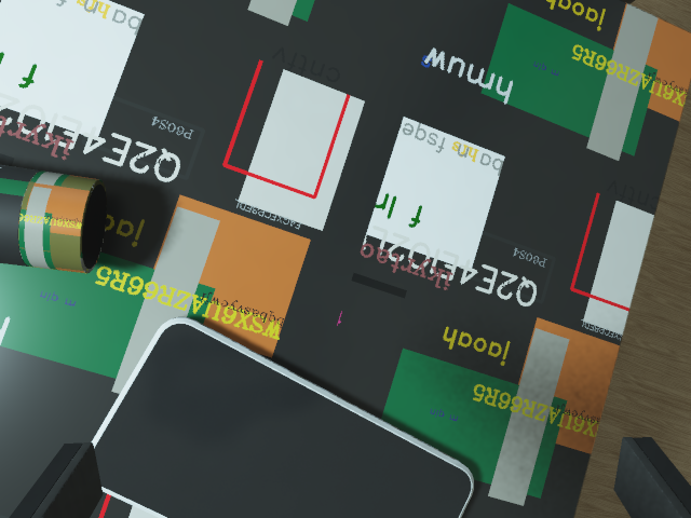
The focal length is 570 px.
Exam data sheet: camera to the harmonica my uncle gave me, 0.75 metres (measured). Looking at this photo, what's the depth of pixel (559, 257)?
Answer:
0.251 metres
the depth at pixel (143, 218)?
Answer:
0.218 metres
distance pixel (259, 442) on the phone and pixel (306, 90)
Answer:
0.14 metres
